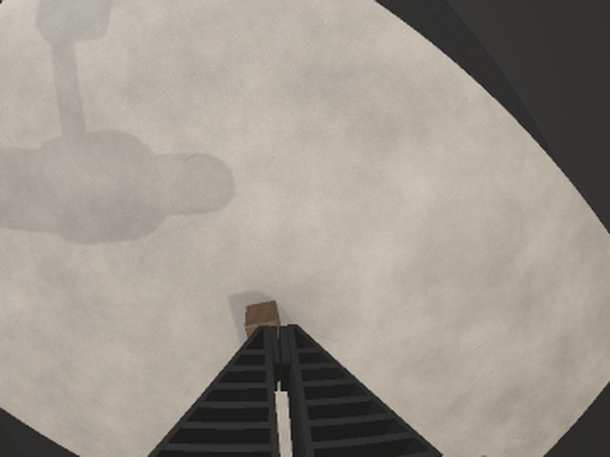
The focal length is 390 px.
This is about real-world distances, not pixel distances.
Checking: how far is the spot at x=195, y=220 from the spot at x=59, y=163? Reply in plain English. Just about 101 mm.
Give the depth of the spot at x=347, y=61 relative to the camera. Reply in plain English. I'd say 223 mm.
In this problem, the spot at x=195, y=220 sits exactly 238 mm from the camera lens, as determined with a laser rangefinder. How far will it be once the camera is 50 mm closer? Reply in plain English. That would be 188 mm.
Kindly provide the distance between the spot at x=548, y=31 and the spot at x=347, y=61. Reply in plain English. It comes to 1145 mm.
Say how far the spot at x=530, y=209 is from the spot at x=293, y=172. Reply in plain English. 180 mm
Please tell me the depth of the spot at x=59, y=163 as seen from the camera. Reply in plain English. 217 mm from the camera.
